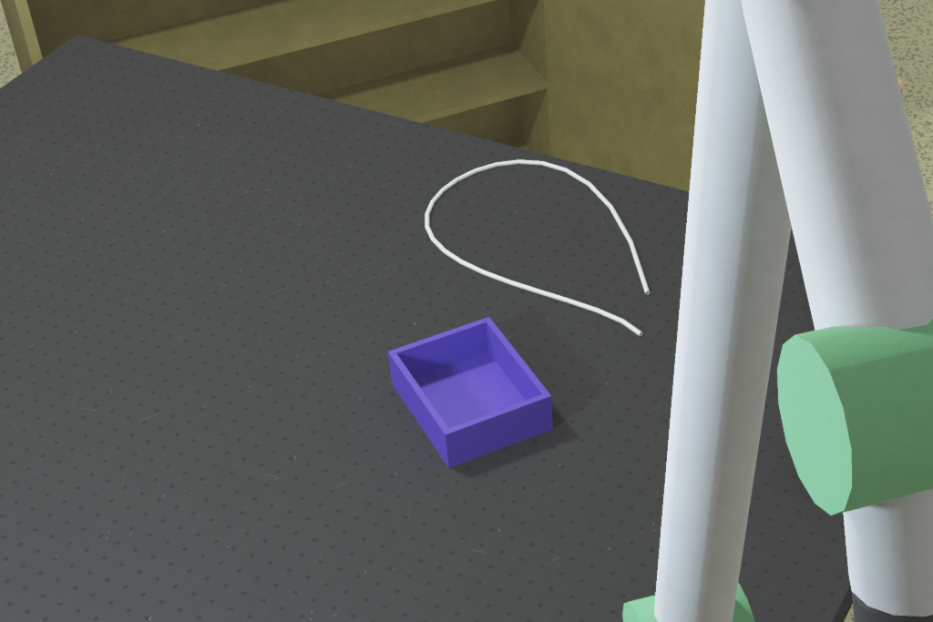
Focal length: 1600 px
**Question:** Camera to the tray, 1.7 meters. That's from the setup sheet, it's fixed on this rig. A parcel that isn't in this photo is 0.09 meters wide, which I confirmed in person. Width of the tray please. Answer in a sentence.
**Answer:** The width across the tray works out to 0.13 meters.

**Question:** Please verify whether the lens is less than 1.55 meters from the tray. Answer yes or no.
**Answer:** no

